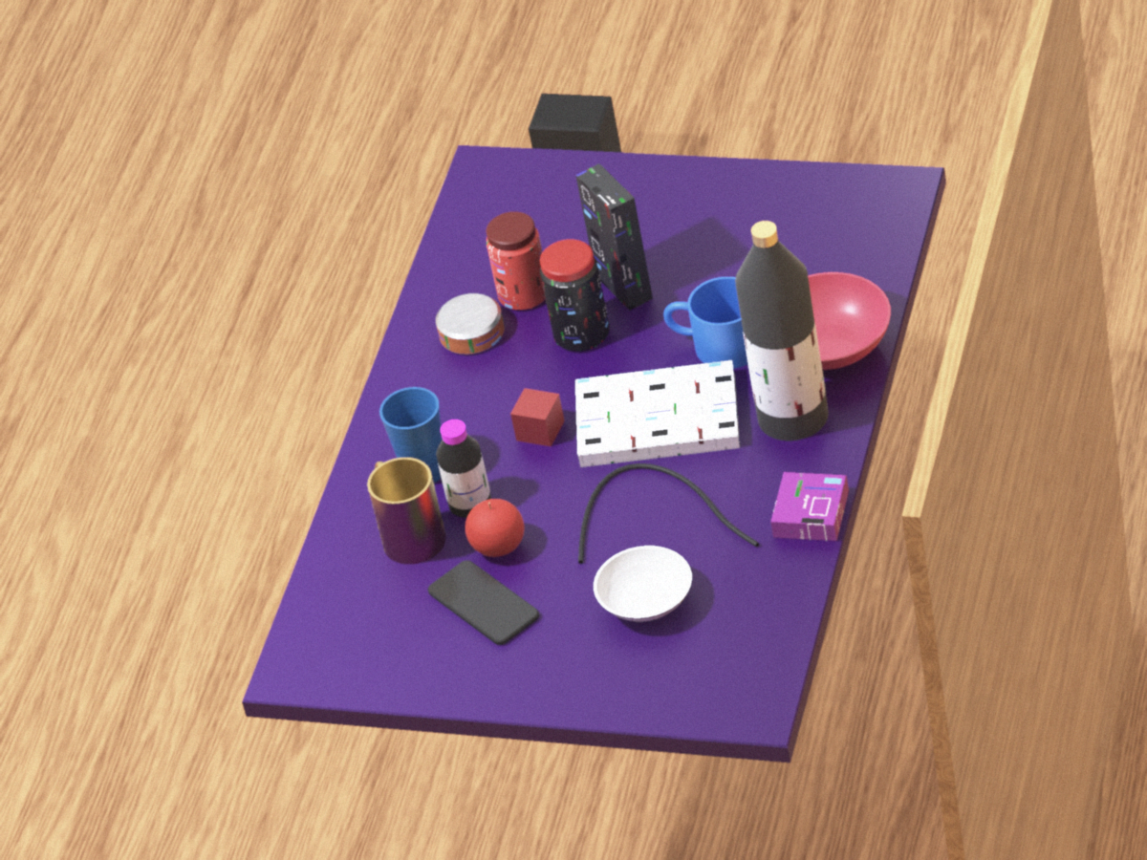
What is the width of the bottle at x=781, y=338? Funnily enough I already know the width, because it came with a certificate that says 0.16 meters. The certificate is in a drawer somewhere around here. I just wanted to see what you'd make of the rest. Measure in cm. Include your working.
Actual size ≈ 16.0 cm (as stated)
So the width is 16.0 cm.
